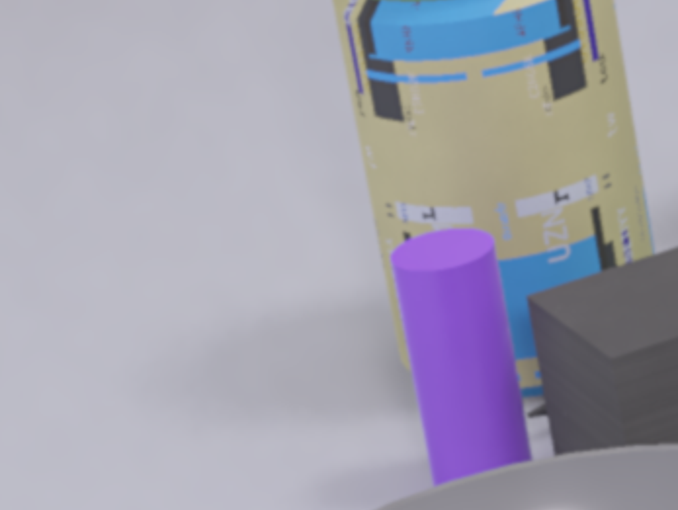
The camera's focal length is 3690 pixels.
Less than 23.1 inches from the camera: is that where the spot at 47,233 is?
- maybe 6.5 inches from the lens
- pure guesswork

no

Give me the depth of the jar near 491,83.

41 inches

